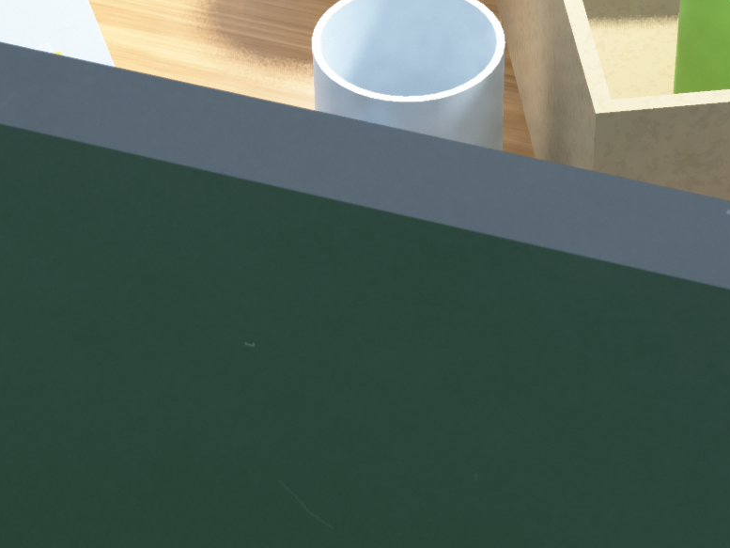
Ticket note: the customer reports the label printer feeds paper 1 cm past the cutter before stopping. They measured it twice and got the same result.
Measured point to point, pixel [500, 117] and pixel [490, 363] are 61.5 cm apart.
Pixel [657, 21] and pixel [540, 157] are 11.8 cm apart.
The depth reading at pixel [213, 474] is 47.3 cm.
